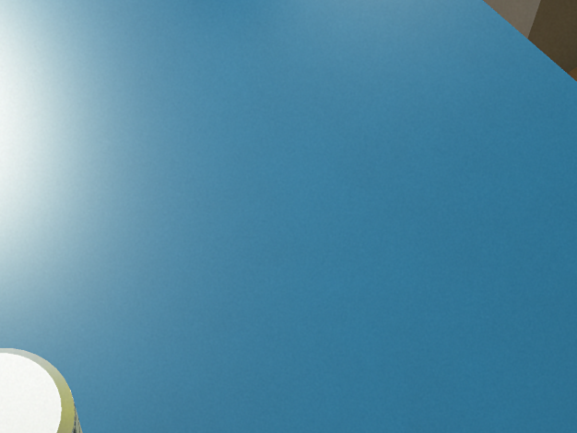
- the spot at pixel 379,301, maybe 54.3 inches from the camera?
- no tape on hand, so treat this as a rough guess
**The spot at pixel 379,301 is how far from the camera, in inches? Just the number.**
21.2

